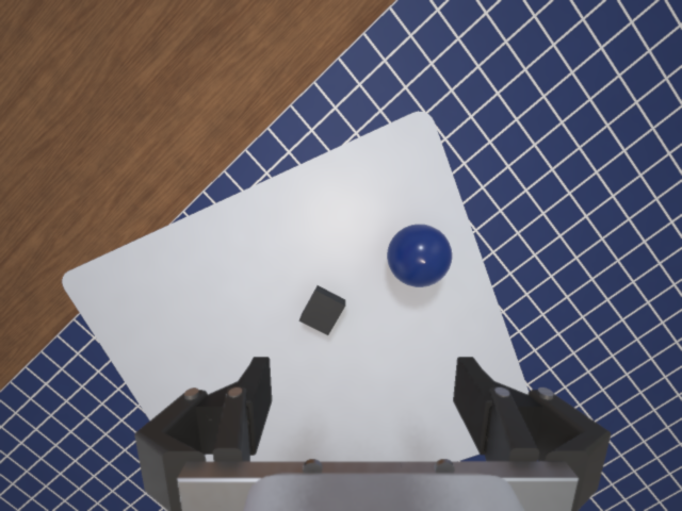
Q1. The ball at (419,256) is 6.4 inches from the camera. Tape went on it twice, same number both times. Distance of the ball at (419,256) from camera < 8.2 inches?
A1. yes

